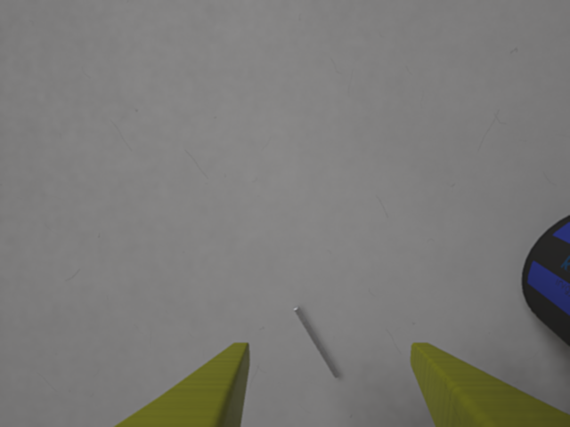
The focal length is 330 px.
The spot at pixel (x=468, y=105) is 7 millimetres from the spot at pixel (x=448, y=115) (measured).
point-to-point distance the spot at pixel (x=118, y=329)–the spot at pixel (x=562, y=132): 199 millimetres.
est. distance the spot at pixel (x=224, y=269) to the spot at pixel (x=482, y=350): 115 millimetres.
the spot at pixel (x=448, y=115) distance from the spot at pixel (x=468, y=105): 7 millimetres.
